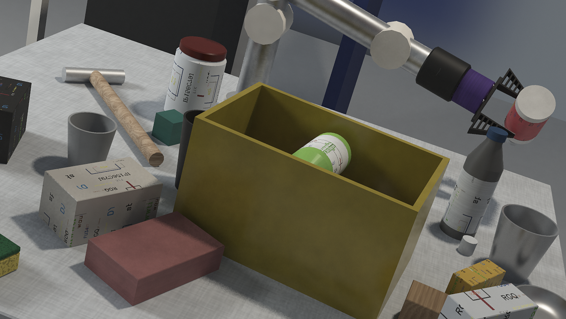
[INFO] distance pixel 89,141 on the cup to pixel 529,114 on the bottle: 69 cm
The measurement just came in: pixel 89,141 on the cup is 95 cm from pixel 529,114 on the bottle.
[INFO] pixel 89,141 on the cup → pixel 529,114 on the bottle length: 95 cm
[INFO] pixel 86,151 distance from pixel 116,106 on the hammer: 32 cm
